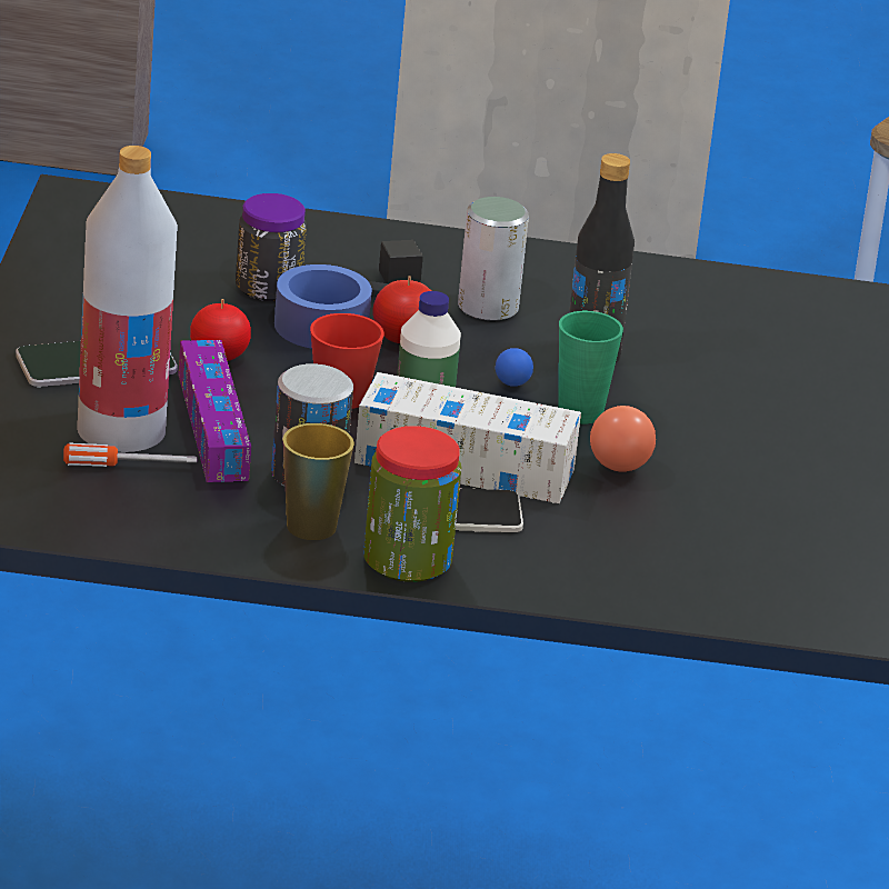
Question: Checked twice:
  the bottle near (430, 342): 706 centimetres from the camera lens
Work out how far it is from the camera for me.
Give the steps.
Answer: Depth = 706.0 cm, as given
Answer: 706.0 cm
